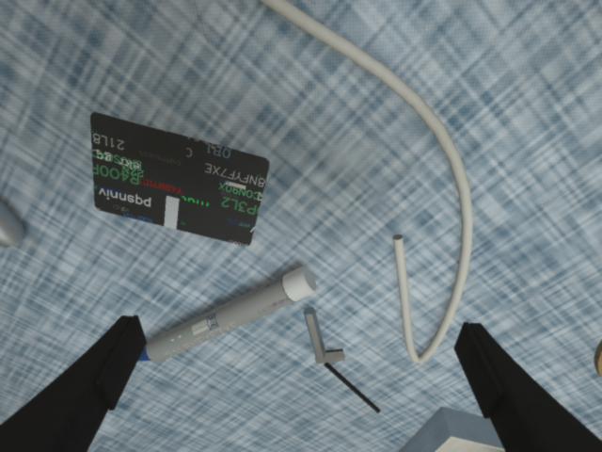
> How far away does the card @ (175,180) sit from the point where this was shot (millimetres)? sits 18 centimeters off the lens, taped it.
180 mm
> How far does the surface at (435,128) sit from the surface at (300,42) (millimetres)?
71 mm
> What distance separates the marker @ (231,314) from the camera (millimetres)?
209 mm
